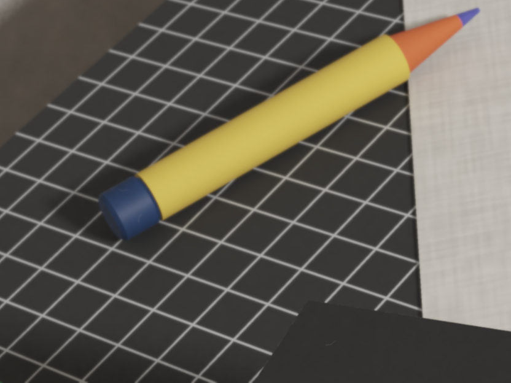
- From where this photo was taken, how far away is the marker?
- Approximately 21.3 in
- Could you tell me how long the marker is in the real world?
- Approximately 4.3 in
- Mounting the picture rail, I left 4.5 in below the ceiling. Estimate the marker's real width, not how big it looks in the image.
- Approximately 0.5 in
